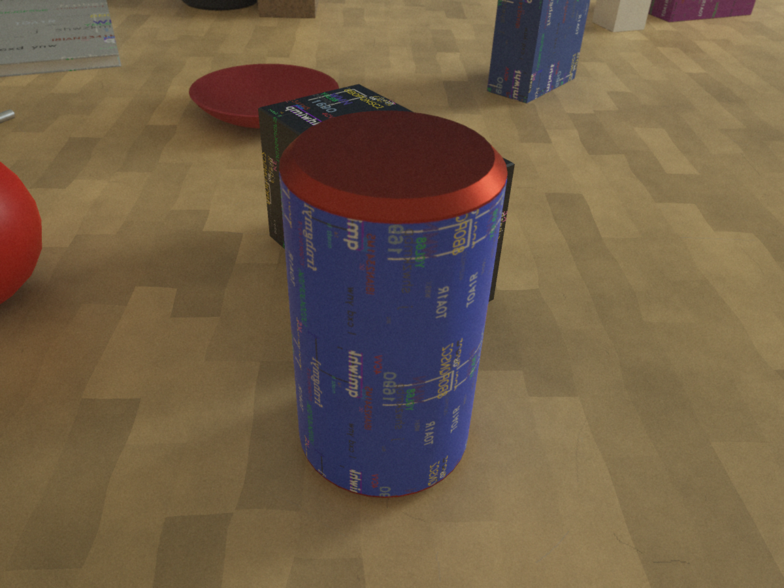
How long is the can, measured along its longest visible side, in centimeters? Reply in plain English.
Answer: Roughly 13 cm at its longest.
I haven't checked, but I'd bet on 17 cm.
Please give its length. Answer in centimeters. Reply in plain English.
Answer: Maybe 13 cm.
